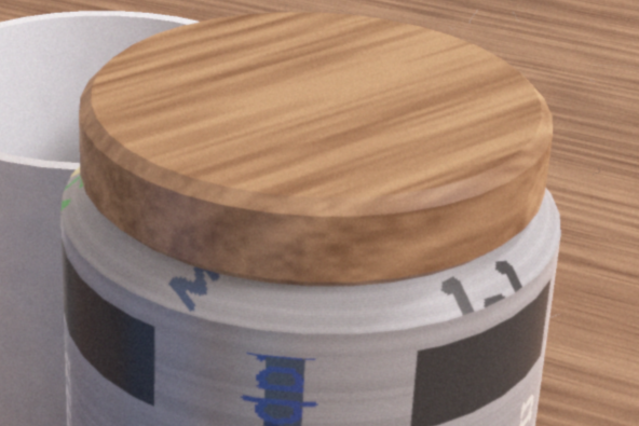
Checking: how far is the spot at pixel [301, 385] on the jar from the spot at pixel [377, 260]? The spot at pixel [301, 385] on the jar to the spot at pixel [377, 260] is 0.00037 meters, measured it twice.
That 0.00037 meters doesn't fit this picture. I'd estimate 0.023 meters.
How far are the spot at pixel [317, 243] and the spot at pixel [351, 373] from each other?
0.022 meters.
